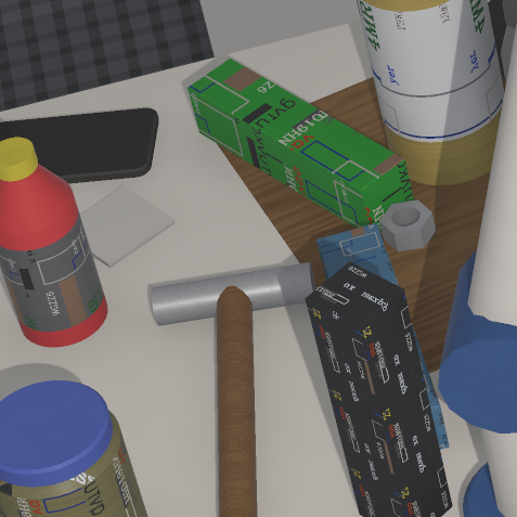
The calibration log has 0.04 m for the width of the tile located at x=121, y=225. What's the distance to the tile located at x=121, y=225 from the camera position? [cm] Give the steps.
Actual span ≈ 4.0 cm (your figure)
Edge pixels: (90, 244), (149, 204)
Span in pixels = √((149 - 90)² + (244 - 204)²) = 71 px
Focal length ≈ 3350 px
Depth = focal length × actual span / span in pixels = 3350 × 4.0 / 71 = 188.7 cm
